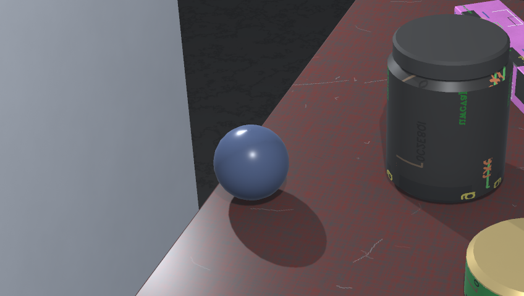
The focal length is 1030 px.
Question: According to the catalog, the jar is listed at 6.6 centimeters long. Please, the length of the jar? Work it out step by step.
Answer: Actual span = 6.6 cm (from the question)
Answer: 6.6 cm
